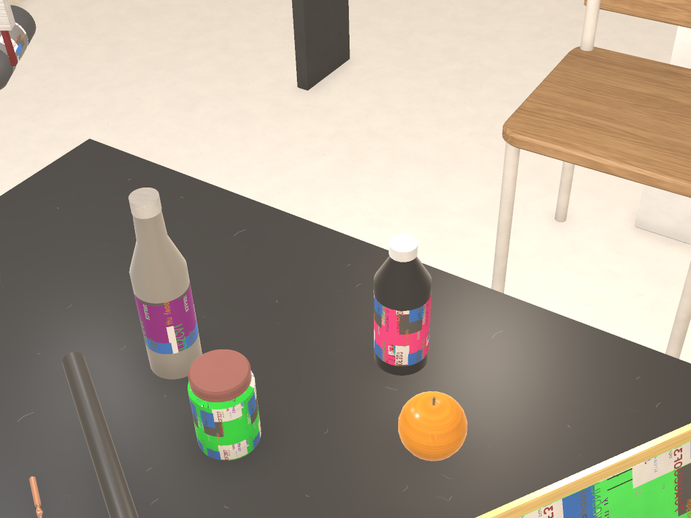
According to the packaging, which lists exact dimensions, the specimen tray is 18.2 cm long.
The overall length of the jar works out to 11.4 cm.
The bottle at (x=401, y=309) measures 6 cm across.
